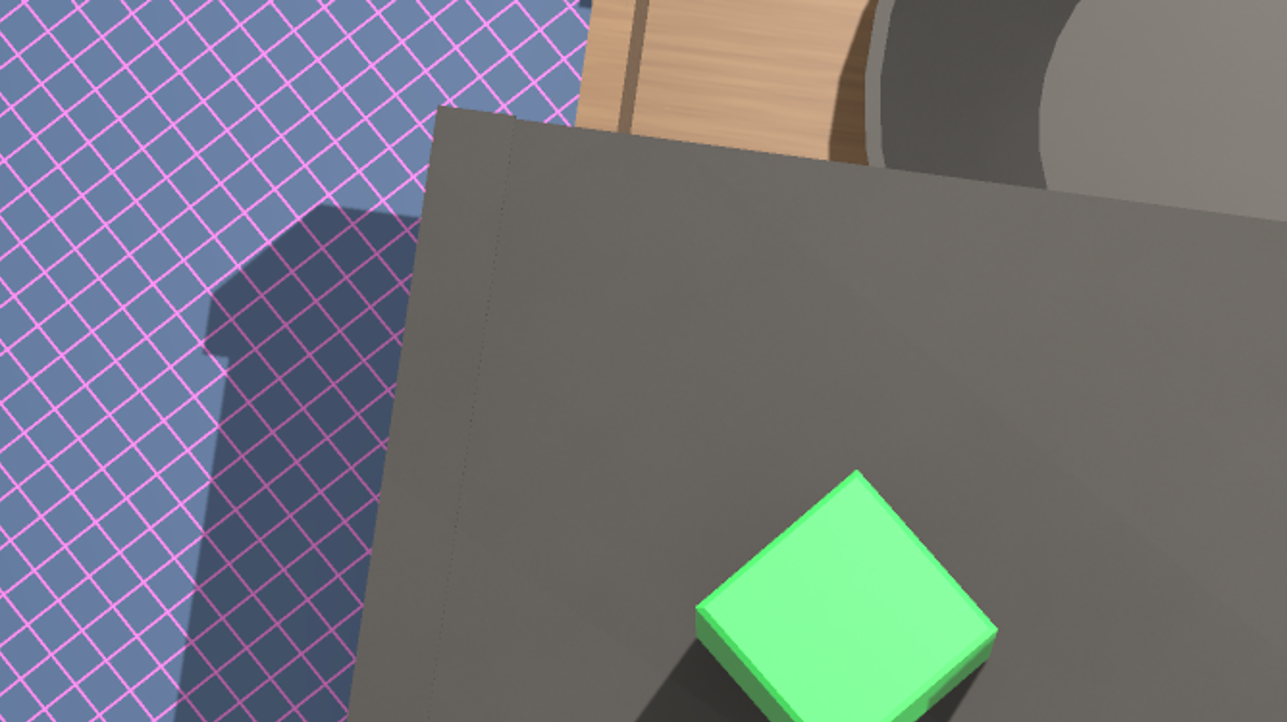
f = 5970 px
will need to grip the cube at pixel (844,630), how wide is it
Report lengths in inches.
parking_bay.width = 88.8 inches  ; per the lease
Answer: The cube at pixel (844,630) measures 1.6 inches across.
